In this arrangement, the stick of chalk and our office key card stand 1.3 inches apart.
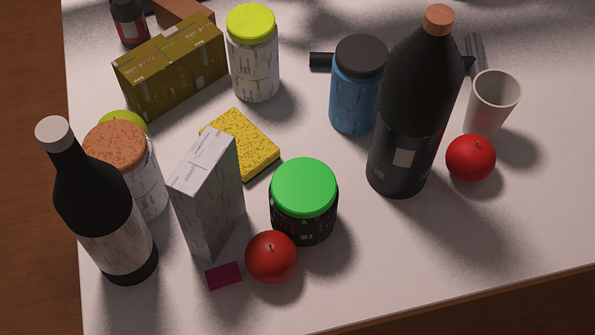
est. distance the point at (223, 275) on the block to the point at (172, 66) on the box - 12.1 inches.
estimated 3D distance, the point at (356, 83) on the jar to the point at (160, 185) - 11.5 inches.
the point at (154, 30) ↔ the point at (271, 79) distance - 9.9 inches.
